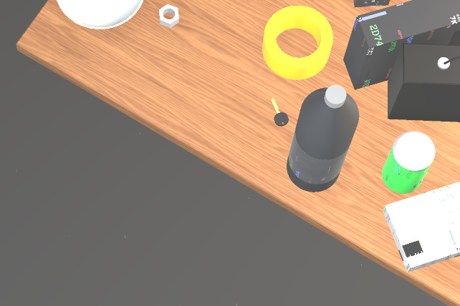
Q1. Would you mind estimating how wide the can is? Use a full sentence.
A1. The true width of the can is 0.06 m.

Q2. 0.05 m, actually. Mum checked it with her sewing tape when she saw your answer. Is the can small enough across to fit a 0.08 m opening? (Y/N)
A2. Y

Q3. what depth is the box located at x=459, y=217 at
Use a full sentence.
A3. Seen from the camera, the box located at x=459, y=217 lies at a depth of 1.85 m.

